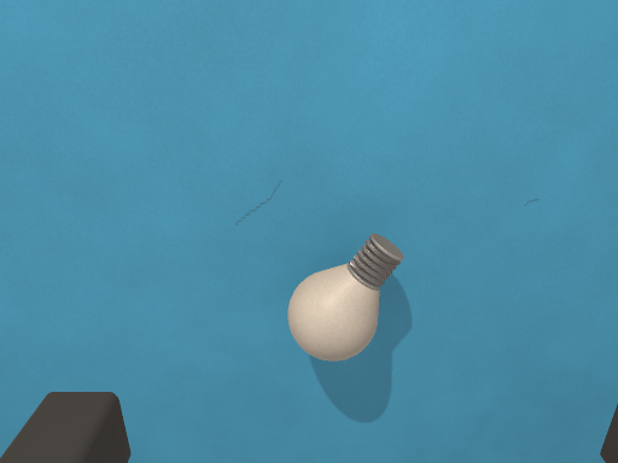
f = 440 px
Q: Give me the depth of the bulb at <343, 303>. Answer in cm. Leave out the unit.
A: 12.4
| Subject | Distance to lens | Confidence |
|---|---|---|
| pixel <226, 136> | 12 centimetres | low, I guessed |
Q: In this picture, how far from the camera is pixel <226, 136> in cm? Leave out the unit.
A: 12.5
